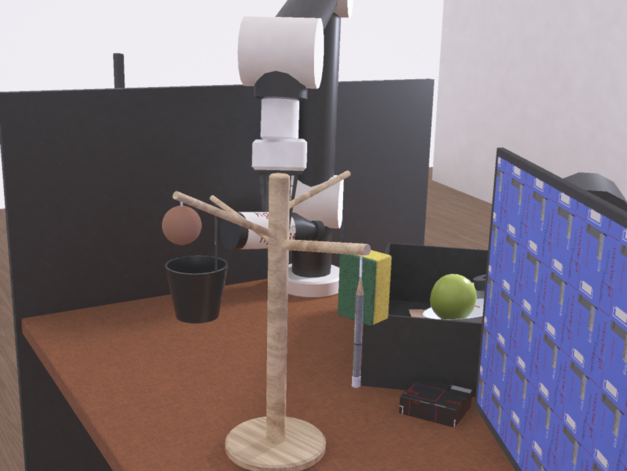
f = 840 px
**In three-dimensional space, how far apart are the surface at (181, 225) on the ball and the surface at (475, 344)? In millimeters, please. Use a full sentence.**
The surface at (181, 225) on the ball and the surface at (475, 344) are 555 millimetres apart.

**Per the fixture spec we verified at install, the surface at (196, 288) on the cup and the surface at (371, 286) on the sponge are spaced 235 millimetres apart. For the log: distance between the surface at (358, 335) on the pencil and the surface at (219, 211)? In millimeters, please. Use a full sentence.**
From the surface at (358, 335) on the pencil to the surface at (219, 211) it is 215 millimetres.

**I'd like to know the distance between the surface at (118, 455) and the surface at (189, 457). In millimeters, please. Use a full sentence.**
A string stretched from the surface at (118, 455) to the surface at (189, 457) would measure 93 millimetres.

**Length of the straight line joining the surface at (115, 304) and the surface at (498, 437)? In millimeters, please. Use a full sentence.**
The segment joining the surface at (115, 304) and the surface at (498, 437) has a length of 914 millimetres.

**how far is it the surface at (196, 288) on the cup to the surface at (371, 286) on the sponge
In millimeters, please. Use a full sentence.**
As the crow flies, the surface at (196, 288) on the cup to the surface at (371, 286) on the sponge is 235 millimetres.

